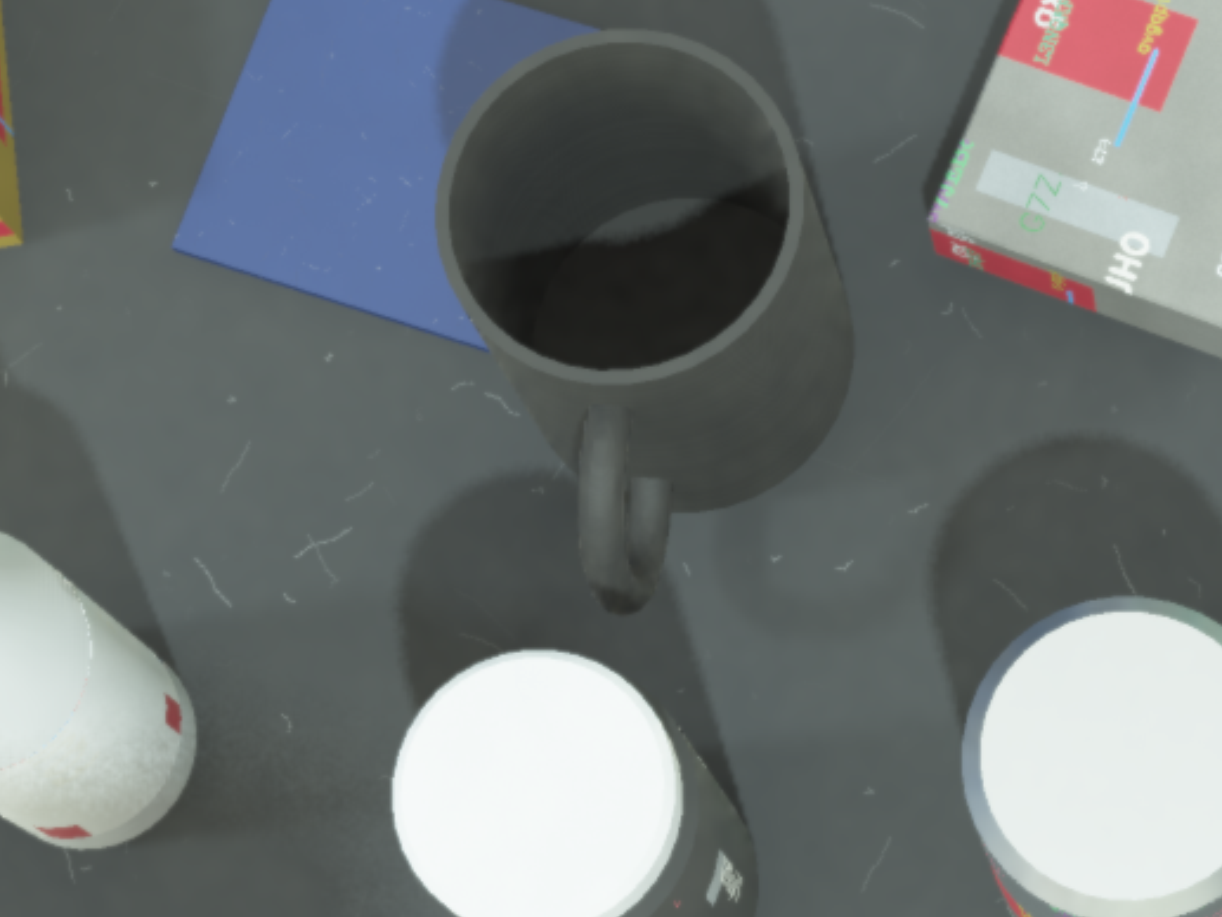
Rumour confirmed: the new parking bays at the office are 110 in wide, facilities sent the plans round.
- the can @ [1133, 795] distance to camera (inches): 34
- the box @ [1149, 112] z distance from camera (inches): 40
